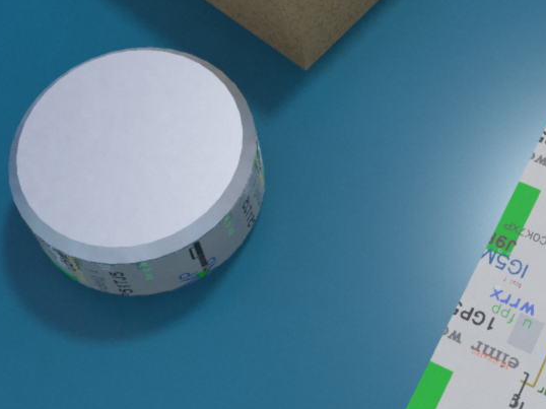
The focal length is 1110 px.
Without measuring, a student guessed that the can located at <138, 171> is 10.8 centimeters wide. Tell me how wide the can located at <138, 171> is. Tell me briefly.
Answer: Around 8.2 centimeters across.
